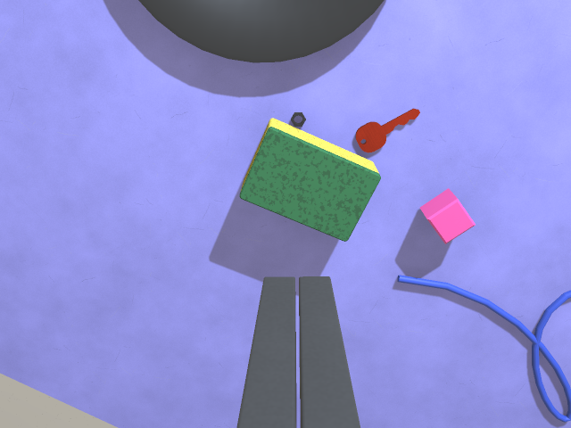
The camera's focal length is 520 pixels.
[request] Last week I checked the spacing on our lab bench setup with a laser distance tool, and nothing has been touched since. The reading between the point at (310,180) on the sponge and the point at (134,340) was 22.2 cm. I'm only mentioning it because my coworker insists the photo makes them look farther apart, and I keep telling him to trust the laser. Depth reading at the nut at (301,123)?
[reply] The distance between the lens and the nut at (301,123) is 38.1 cm.
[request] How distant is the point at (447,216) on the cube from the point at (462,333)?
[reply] Measured point to point, the point at (447,216) on the cube and the point at (462,333) are 12.8 cm apart.
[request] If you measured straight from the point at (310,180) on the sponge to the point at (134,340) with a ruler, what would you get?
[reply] The Euclidean distance from the point at (310,180) on the sponge to the point at (134,340) measures 22.2 cm.
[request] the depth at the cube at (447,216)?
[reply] The z-distance from the camera to the cube at (447,216) is 38.4 cm.
